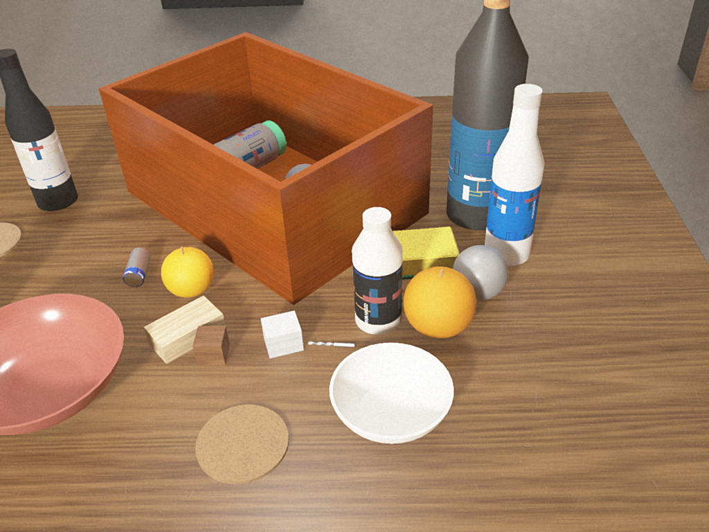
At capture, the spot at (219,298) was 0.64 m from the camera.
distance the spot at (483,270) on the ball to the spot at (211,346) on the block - 0.233 m
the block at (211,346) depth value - 0.562 m
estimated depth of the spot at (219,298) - 0.64 m
